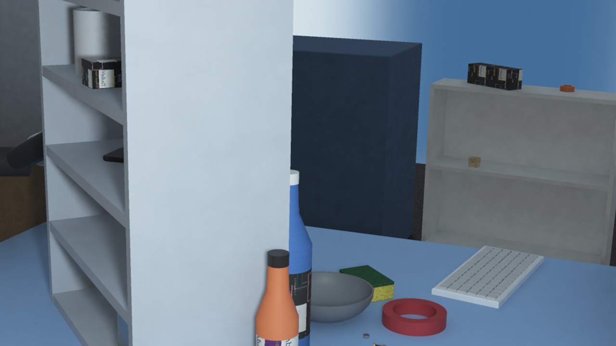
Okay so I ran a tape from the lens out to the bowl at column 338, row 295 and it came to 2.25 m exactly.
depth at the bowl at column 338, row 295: 2.25 m
